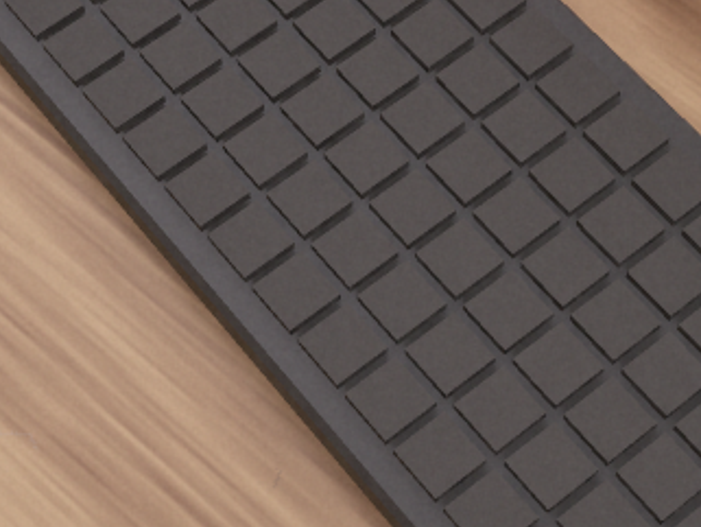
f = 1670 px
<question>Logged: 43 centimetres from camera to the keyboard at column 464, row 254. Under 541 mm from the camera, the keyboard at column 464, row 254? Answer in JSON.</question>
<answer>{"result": true}</answer>
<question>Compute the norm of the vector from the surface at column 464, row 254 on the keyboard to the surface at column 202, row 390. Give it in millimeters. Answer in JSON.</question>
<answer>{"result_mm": 77}</answer>
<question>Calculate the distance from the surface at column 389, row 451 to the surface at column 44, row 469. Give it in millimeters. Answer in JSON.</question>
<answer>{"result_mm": 89}</answer>
